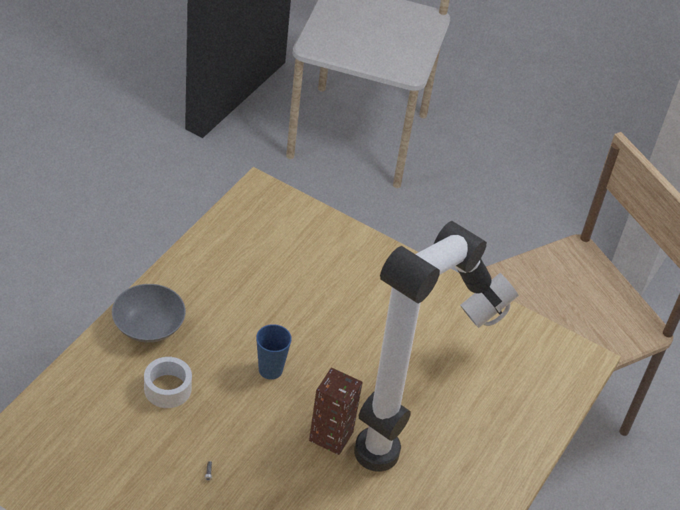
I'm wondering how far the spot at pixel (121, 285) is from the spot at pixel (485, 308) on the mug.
5.2 ft.

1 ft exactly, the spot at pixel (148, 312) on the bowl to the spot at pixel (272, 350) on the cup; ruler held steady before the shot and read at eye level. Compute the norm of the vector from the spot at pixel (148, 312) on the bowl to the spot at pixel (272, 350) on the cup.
1 ft.

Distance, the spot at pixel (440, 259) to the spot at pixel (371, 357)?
1.9 ft.

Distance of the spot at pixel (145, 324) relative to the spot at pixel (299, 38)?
5.1 ft.

